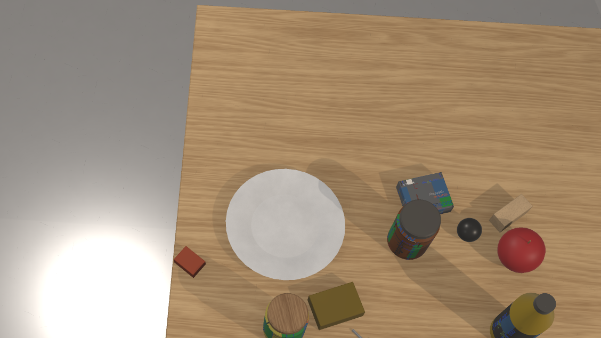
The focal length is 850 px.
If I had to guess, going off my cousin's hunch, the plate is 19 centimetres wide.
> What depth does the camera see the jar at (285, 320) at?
Roughly 135 centimetres from the viewpoint.
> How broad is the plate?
21 centimetres
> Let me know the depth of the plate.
About 152 centimetres from the camera.
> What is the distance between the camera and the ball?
About 148 centimetres.
